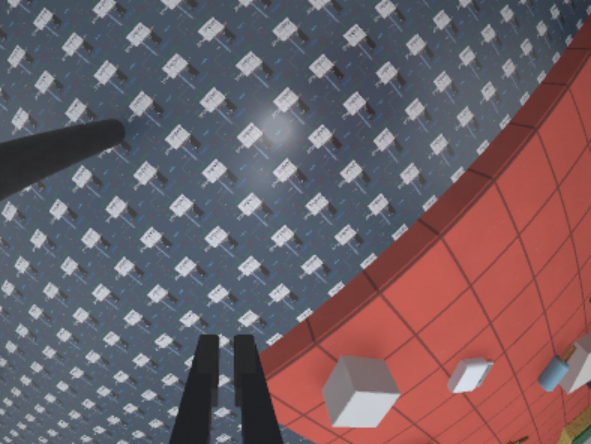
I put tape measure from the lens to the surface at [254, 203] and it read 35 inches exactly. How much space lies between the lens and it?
35 inches.
